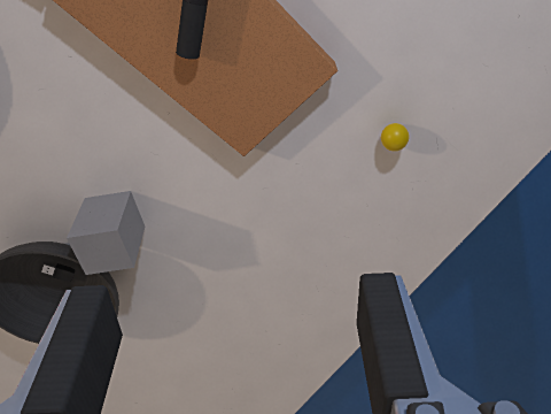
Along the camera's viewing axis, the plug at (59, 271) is 22 in out.
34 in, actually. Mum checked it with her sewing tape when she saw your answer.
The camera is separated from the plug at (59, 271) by 34 in.
